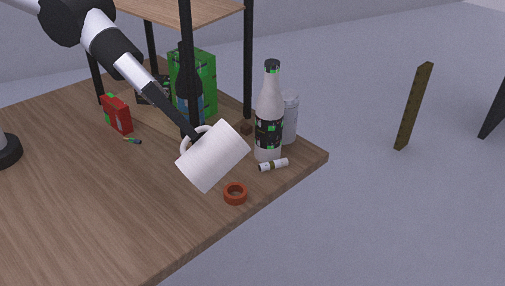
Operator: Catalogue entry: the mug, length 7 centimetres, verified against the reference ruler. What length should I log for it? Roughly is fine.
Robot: 7 centimetres
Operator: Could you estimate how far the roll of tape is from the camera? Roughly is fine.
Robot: 56 centimetres
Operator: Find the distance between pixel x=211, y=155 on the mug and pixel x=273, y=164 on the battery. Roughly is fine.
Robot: 23 centimetres
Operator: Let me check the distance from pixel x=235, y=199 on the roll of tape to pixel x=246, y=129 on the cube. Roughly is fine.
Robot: 17 centimetres
